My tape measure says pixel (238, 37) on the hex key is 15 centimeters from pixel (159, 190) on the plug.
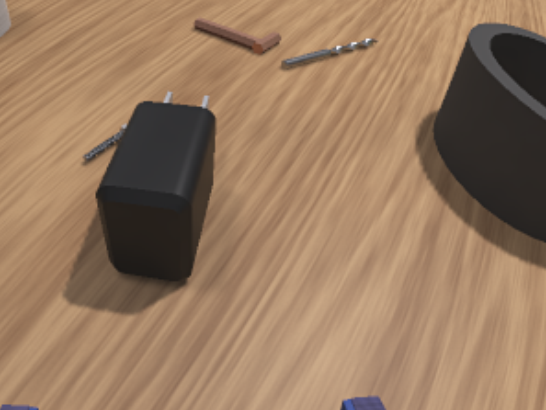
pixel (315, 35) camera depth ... 26.4 centimeters
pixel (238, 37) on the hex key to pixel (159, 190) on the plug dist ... 15 centimeters
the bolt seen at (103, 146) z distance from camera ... 17.6 centimeters
